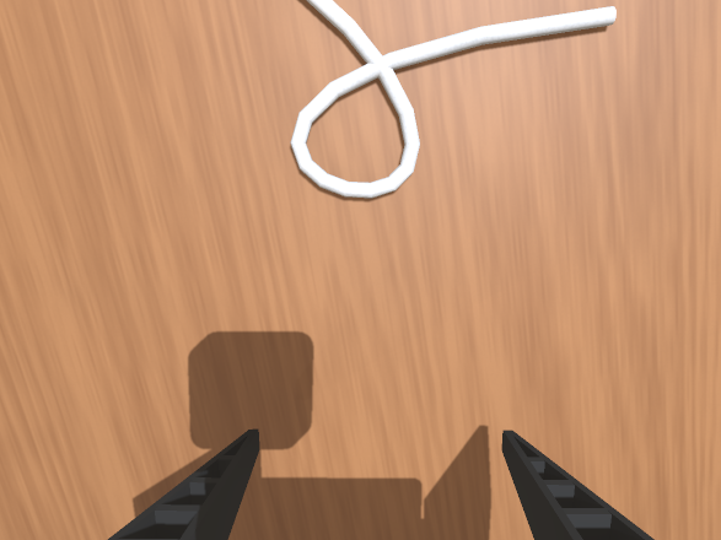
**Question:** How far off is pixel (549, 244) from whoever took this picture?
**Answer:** Approx. 17 cm.

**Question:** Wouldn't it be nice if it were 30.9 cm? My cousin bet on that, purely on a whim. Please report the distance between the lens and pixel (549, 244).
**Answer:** Approx. 17 cm.

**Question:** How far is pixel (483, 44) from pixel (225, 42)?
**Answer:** Approx. 8.6 cm.

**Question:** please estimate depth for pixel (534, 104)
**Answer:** Approx. 16.1 cm.

